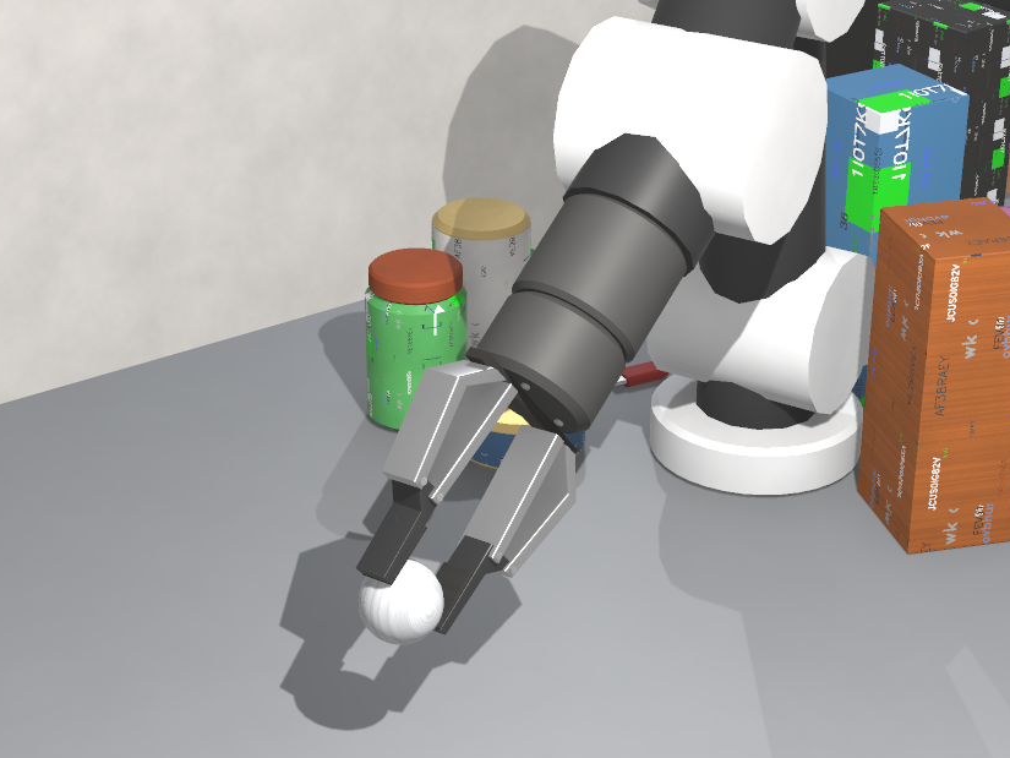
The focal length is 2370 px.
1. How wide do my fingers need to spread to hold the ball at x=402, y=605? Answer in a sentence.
In reality, the ball at x=402, y=605 is 4.1 cm wide.
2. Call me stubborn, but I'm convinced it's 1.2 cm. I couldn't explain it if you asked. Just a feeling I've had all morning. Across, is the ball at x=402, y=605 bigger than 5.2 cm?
no
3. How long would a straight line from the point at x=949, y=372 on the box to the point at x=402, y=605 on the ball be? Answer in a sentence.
A string stretched from the point at x=949, y=372 on the box to the point at x=402, y=605 on the ball would measure 38.9 cm.
